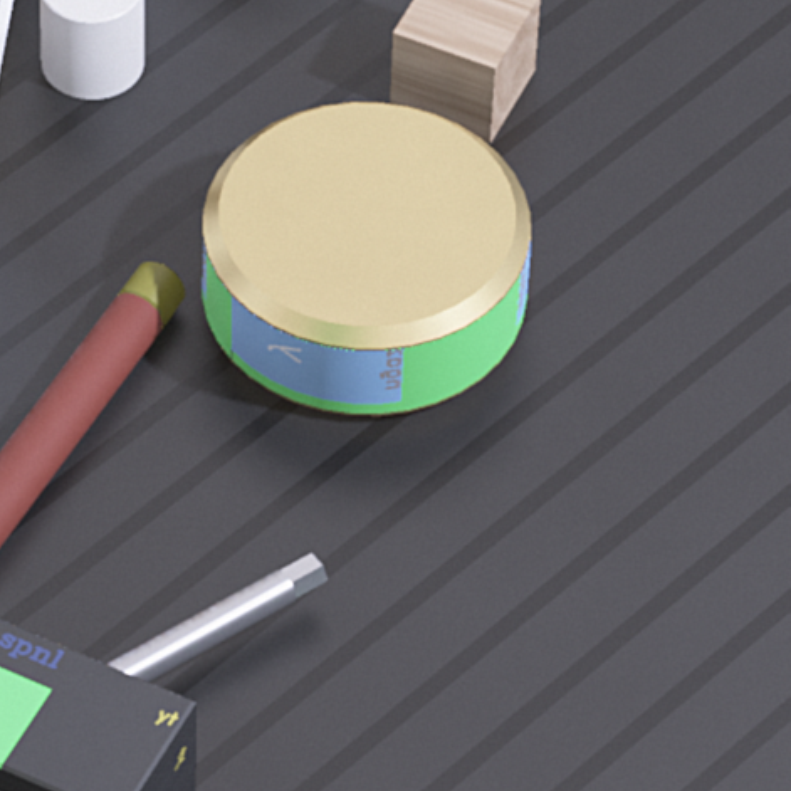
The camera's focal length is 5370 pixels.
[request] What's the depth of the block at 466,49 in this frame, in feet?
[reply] 4.7 ft
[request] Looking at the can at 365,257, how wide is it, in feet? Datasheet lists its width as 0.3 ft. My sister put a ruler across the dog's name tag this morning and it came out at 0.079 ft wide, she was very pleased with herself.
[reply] 0.3 ft
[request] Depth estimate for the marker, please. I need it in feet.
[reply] 4.9 ft
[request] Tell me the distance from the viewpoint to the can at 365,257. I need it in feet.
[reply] 5 ft
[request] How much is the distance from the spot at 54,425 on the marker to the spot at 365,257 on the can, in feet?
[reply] 0.3 ft
